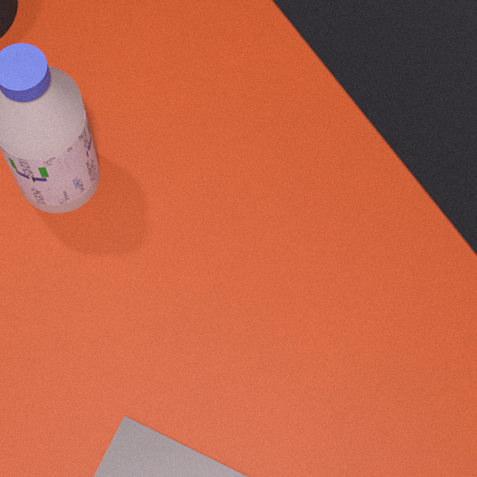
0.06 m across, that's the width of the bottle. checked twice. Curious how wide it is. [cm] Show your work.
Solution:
Actual size = 6.0 cm, as given
No estimate is needed, so the answer is 6.0 cm.
